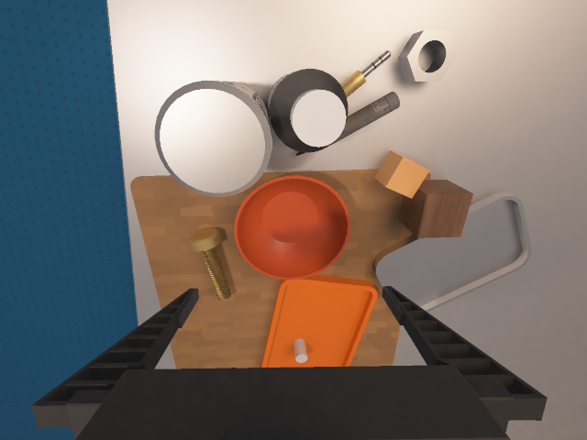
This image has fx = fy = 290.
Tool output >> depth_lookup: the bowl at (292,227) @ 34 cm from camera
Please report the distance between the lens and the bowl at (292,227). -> 34 cm
